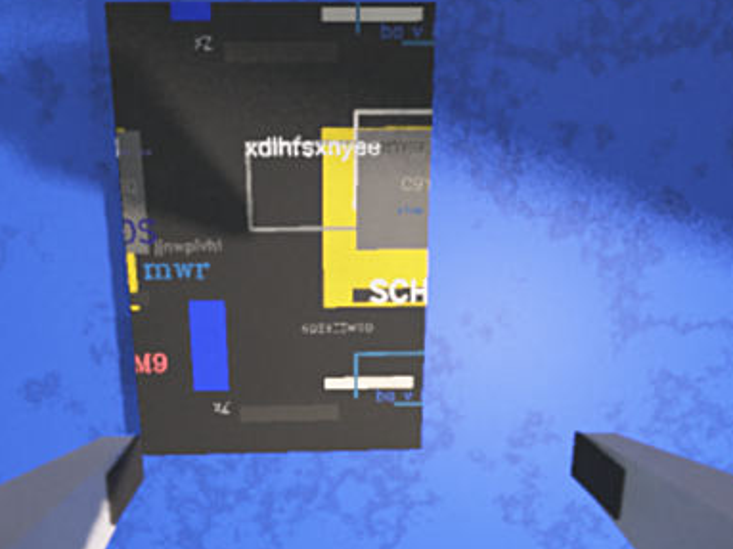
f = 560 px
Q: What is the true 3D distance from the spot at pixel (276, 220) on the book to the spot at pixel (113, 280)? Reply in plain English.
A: A straight line from the spot at pixel (276, 220) on the book to the spot at pixel (113, 280) would be 9.6 centimetres long.
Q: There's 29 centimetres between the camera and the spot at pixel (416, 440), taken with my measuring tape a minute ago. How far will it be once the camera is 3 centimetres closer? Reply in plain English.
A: That would be 26 centimetres.
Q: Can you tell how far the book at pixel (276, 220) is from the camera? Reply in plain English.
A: The distance between the lens and the book at pixel (276, 220) is 27 centimetres.
